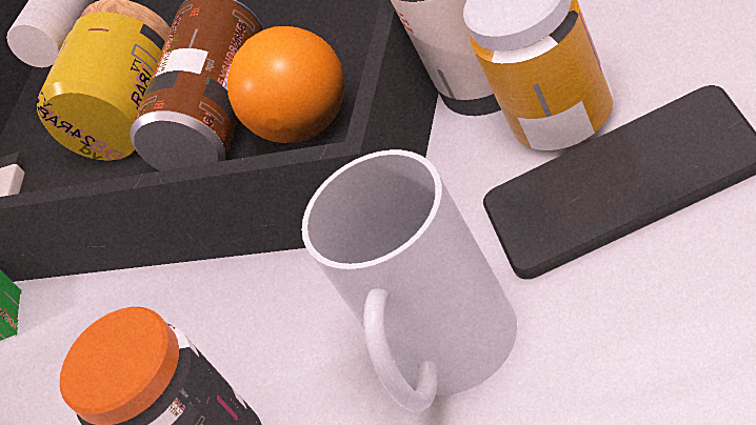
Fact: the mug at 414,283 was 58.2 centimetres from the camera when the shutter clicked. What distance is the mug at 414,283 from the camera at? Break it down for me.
Distance = 58.2 cm (given)
No estimate is needed, so the answer is 58.2 cm.
